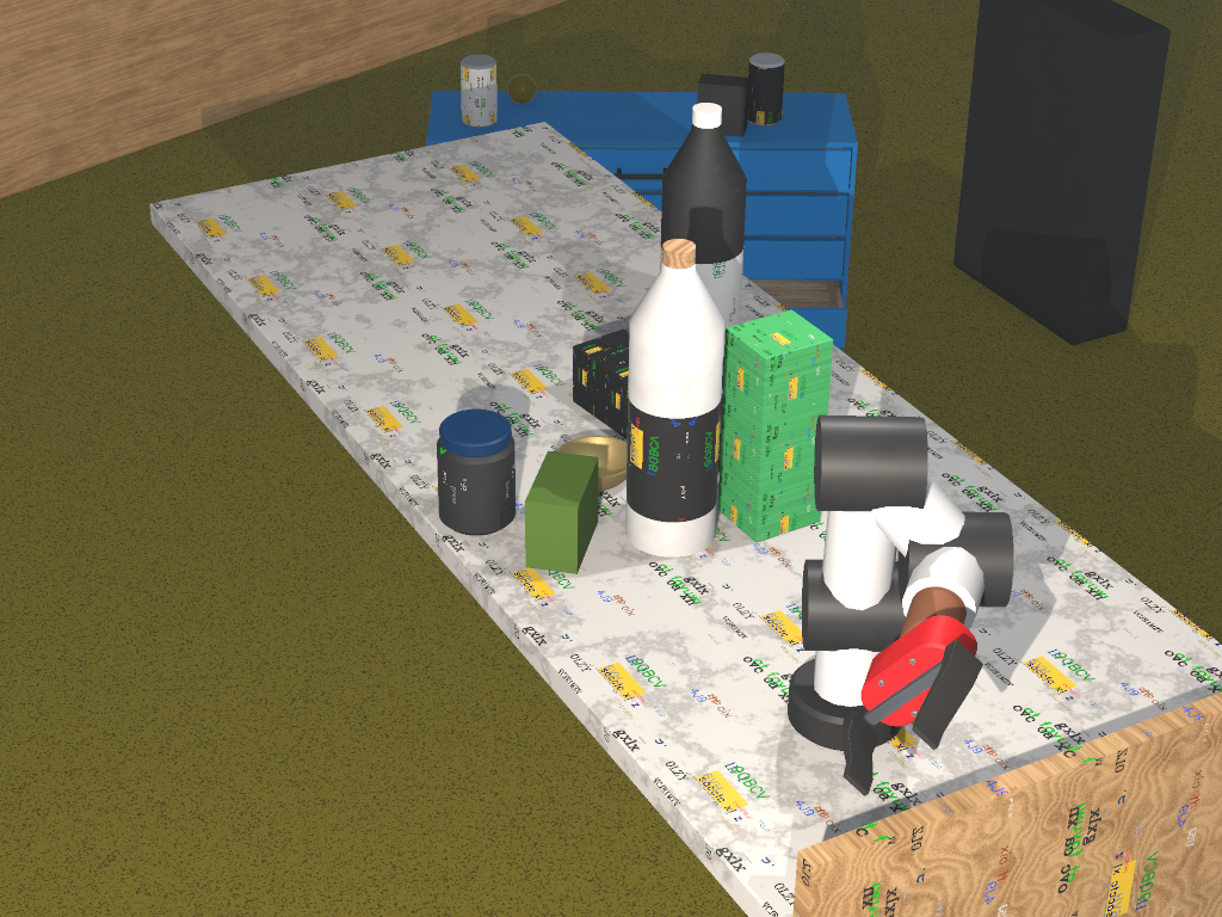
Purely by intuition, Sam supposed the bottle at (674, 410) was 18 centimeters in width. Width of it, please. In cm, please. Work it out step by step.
Distance: about 214.9 cm
Opposite edges: (628, 397), (719, 399)
Size in the image = sqrt((719 - 628)^2 + (399 - 397)^2) = 91 px
Focal length: about 2300 px
Real size = distance * size in the image / focal length = 214.9 * 91 / 2300 = 8.5 cm
